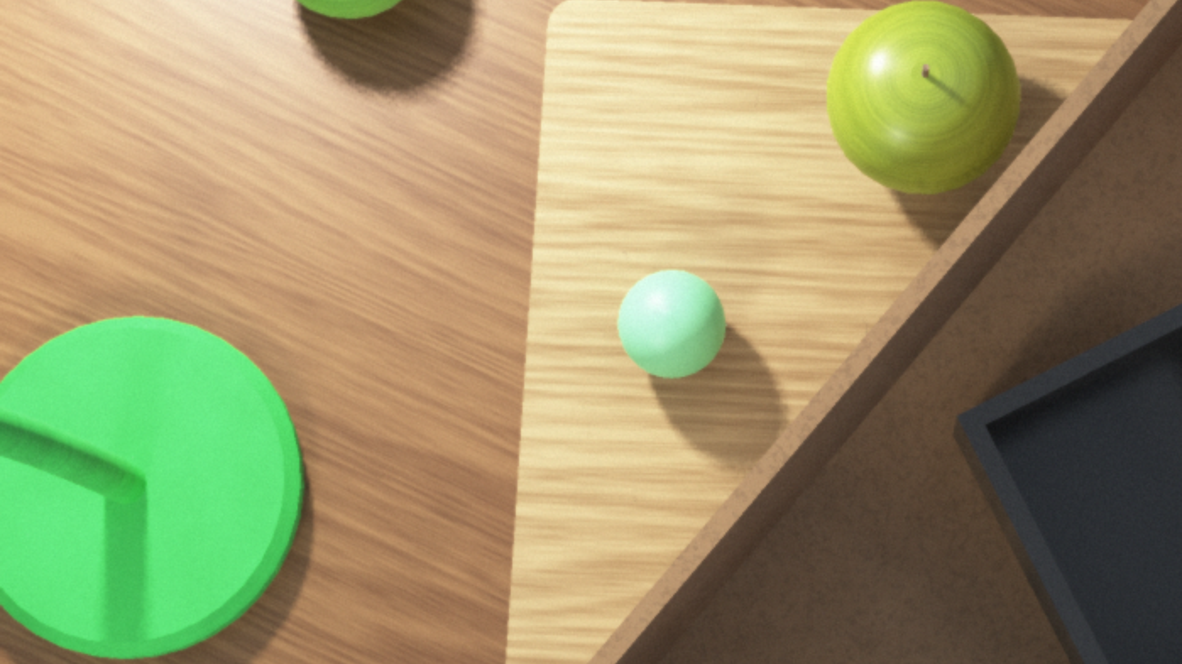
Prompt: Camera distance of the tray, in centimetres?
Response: 111.3

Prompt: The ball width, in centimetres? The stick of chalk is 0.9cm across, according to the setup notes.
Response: 3.9

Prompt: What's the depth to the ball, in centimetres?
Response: 109.8

